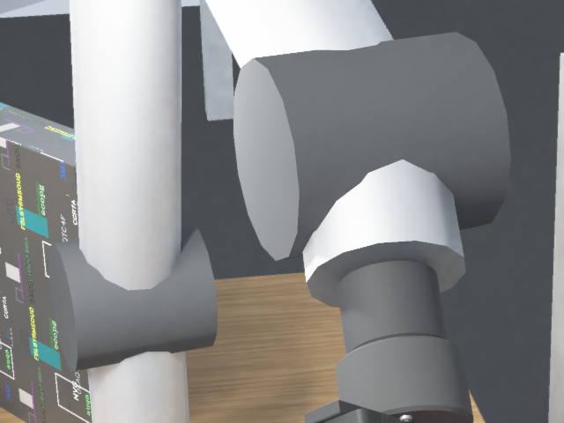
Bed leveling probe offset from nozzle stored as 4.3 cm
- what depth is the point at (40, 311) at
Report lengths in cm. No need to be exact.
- Looks like 129 cm.
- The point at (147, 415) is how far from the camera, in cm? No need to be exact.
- 115 cm.
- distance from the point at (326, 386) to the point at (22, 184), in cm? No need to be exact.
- That's roughly 34 cm.
